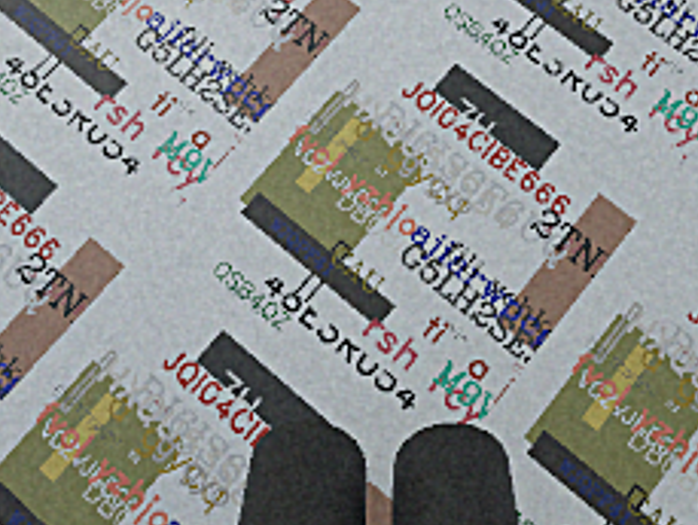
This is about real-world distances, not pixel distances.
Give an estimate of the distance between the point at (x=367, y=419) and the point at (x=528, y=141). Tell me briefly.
Looks like 46 mm.
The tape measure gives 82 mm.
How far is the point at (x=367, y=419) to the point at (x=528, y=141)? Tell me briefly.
According to the information above, 82 mm.
